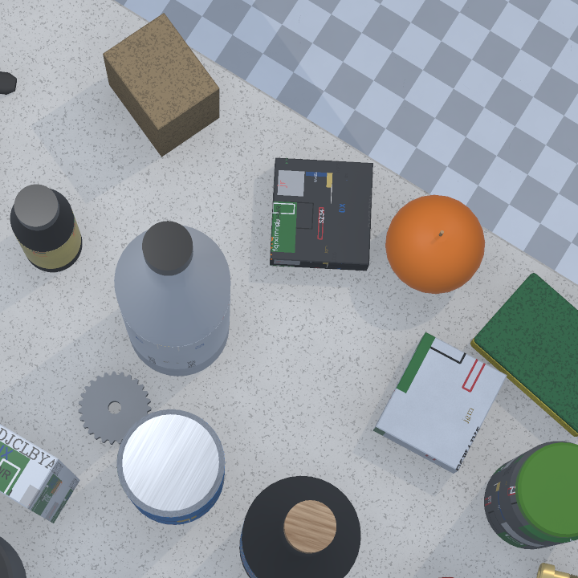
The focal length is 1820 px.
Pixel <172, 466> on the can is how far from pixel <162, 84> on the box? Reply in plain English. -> The segment joining pixel <162, 84> on the box and pixel <172, 466> on the can has a length of 0.281m.
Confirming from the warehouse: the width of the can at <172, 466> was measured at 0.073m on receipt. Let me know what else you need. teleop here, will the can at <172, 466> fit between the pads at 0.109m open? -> yes
